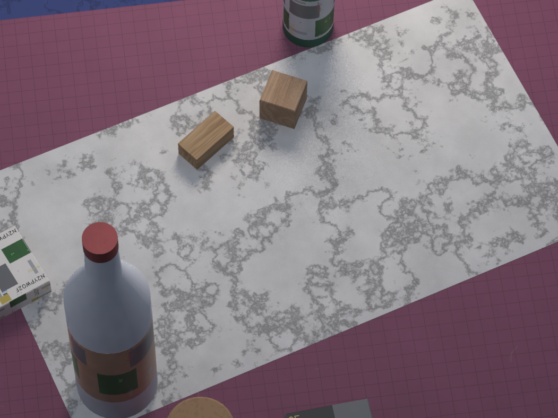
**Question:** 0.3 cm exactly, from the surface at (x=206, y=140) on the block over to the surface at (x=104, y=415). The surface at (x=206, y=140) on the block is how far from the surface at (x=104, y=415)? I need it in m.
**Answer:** It looks closer to 0.3 m, so I'd double-check that 0.3 cm.

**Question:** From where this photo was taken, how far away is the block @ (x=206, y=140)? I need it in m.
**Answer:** 2.45 m.

